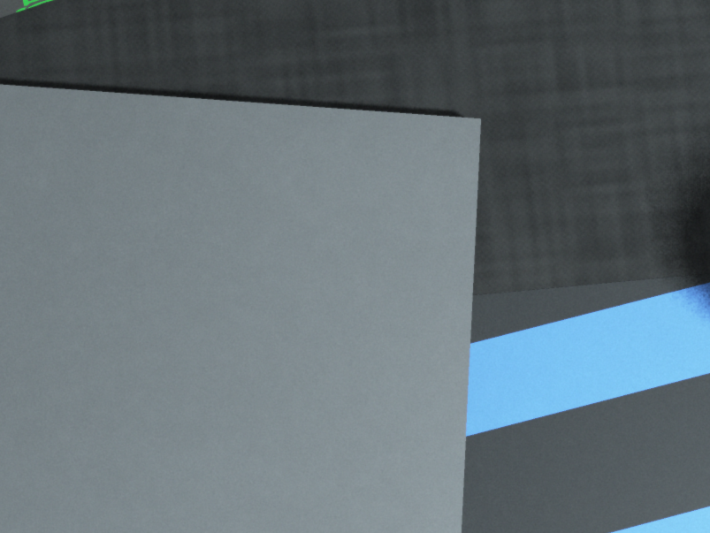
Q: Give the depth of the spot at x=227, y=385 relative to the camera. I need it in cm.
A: 50.2 centimetres.
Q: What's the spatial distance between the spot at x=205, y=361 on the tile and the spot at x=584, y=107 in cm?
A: 9 centimetres.
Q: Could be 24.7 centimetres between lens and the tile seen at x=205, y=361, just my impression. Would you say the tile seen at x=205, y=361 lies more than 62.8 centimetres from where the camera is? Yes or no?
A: No.
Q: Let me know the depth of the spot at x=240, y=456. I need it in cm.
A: 50 centimetres.
